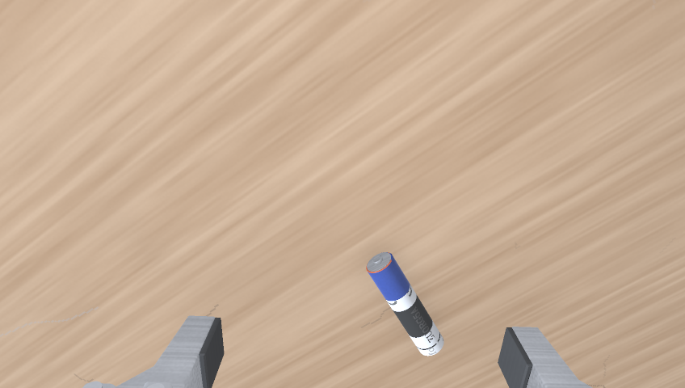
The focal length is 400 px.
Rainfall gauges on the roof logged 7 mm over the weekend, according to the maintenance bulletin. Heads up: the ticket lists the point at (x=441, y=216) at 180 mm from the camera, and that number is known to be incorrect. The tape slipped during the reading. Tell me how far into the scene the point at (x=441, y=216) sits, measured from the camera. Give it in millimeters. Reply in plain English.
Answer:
Depth: 139 mm.
